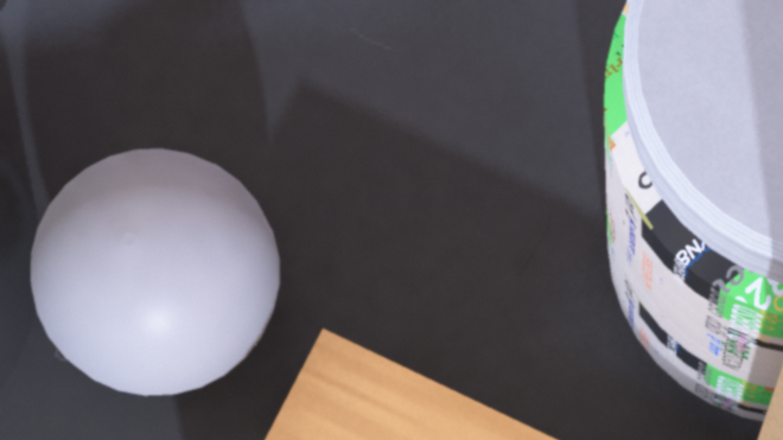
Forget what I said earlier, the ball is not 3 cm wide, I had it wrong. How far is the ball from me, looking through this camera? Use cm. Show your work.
Real span ~ 4.4 cm
Edges: (44, 327), (263, 217)
Apparent span = sqrt((263 - 44)**2 + (327 - 217)**2) = 245 px
Focal length ~ 2150 px
Distance from the camera = focal length * real span / apparent span = 2150 * 4.4 / 245 = 38.6 cm
